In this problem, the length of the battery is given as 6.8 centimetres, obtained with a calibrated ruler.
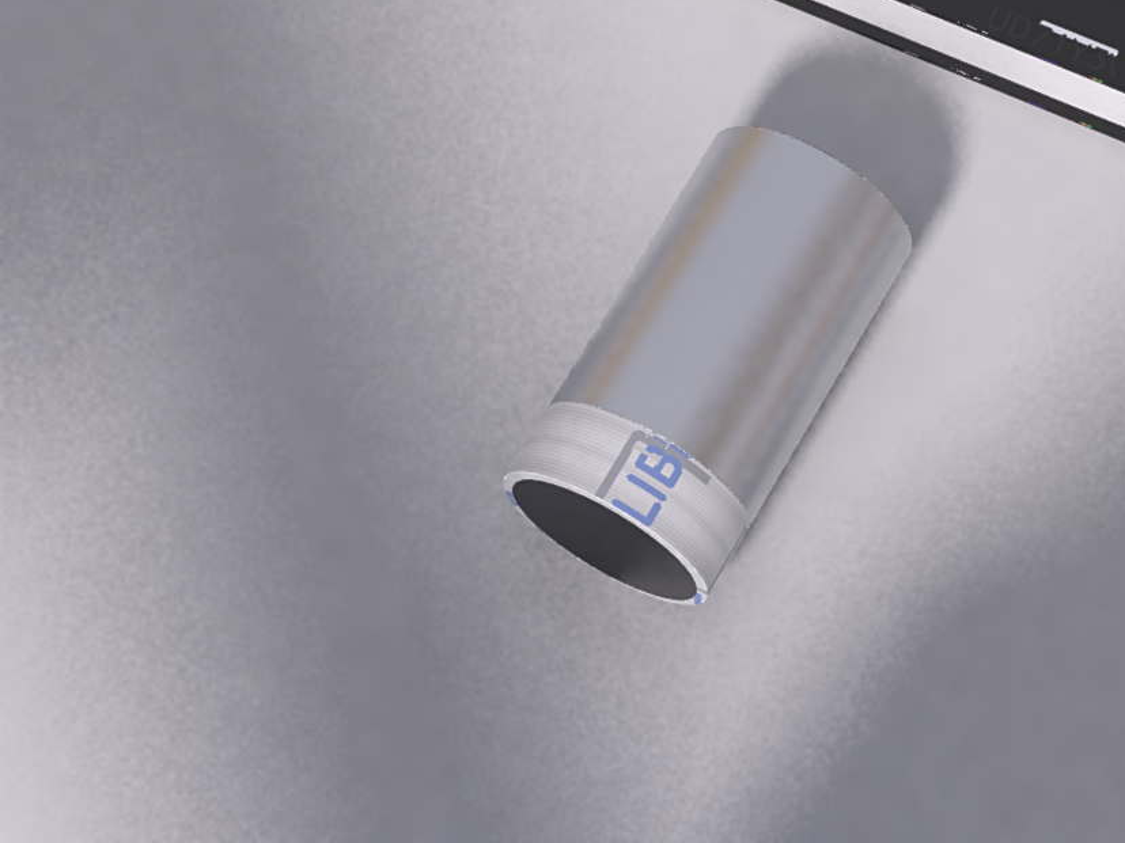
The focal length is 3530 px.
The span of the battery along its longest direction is 6.8 centimetres.
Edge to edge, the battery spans 3.2 centimetres.
